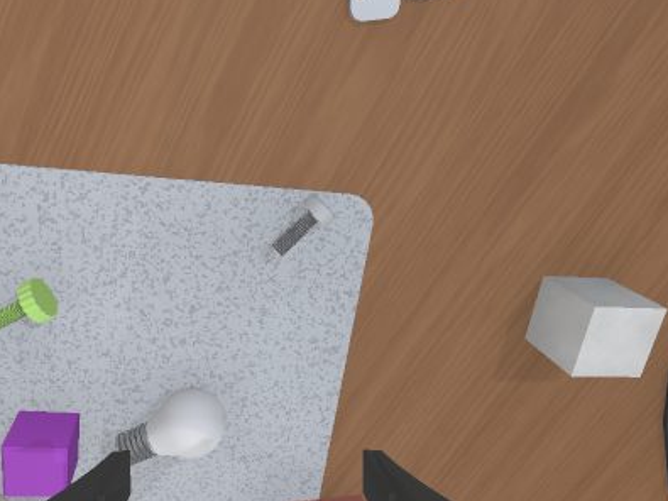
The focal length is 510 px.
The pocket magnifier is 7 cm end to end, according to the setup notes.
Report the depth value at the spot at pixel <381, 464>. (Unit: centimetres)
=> Roughly 13 cm.
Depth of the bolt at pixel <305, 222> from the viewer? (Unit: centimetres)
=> Roughly 22.5 cm.
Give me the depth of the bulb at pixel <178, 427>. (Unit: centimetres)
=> Roughly 22.1 cm.
